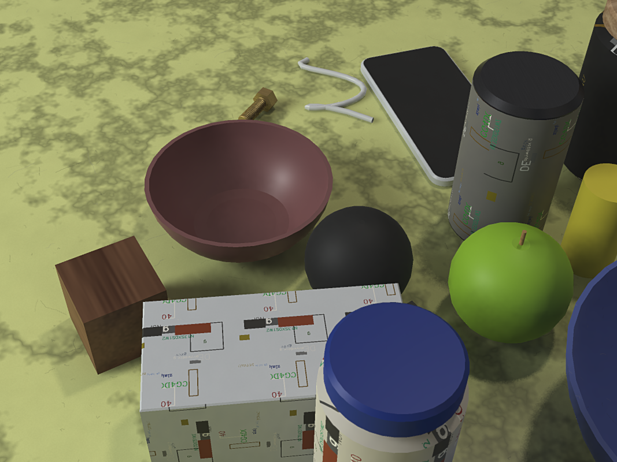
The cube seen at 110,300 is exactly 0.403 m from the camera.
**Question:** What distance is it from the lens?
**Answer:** Using the given value, 0.403 m.

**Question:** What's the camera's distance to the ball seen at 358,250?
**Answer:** The depth is 0.414 m.

